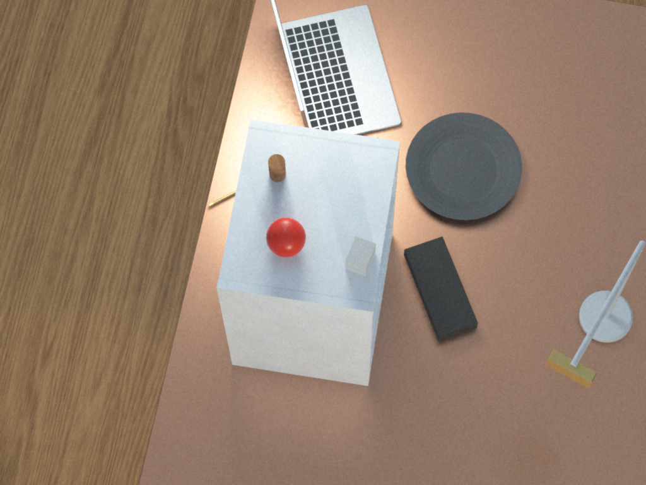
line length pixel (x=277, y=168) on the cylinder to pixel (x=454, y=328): 0.6 m
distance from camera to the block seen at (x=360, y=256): 3.1 m
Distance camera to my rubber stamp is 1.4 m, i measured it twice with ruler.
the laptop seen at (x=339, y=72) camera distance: 3.8 m
